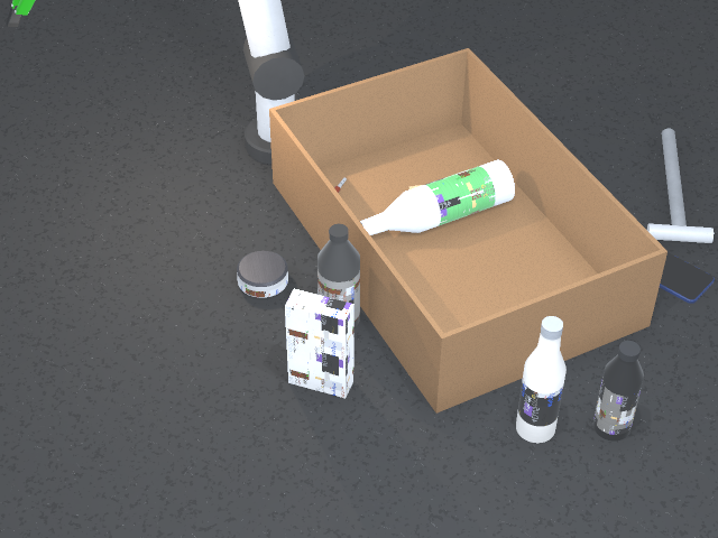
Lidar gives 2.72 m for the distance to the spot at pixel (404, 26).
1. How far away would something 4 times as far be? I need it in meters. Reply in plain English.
It works out to 10.88 m.
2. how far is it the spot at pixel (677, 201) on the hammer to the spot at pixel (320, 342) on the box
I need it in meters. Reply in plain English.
The segment joining the spot at pixel (677, 201) on the hammer and the spot at pixel (320, 342) on the box has a length of 0.75 m.
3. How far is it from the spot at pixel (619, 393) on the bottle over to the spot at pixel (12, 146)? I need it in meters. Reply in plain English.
Taking depth into account, the spot at pixel (619, 393) on the bottle and the spot at pixel (12, 146) are 1.24 m apart.
